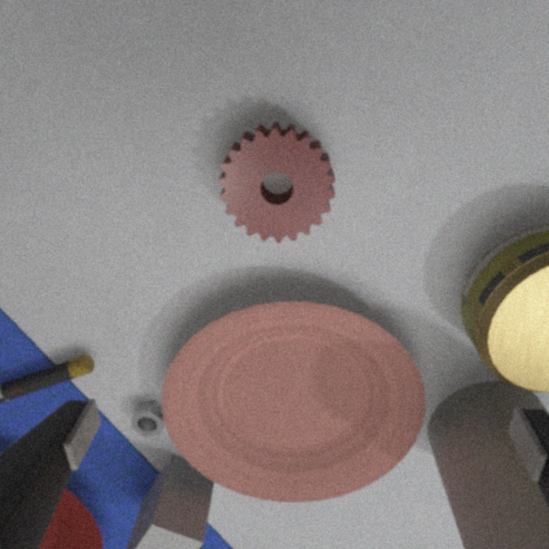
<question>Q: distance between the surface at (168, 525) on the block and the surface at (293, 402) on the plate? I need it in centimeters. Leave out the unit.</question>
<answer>10</answer>
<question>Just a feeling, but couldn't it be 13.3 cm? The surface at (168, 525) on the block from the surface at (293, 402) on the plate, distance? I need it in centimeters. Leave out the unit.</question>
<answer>10</answer>
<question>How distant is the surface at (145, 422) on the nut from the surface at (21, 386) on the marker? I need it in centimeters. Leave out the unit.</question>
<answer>7.5</answer>
